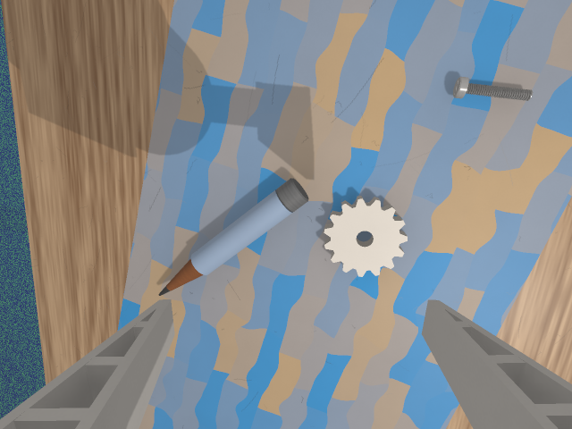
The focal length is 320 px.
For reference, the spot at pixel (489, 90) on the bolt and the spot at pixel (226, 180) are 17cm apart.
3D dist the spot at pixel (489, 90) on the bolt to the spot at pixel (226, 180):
17cm
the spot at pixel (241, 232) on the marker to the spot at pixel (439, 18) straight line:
17.4cm
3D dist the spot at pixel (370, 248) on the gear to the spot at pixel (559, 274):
12.1cm
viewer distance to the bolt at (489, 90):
18.4cm
